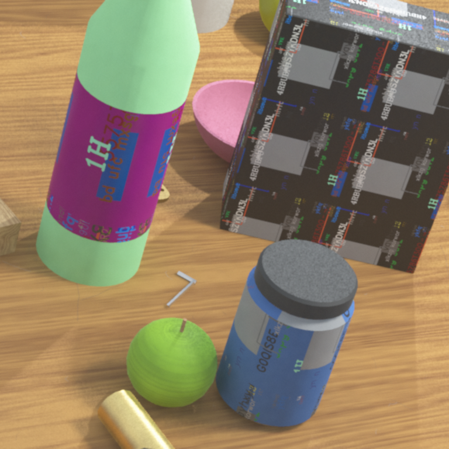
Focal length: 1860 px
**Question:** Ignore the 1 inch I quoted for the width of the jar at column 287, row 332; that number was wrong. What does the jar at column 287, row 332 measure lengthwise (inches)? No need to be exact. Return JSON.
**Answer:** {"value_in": 5}

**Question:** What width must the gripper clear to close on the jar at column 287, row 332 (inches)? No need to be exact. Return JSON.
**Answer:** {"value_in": 3}

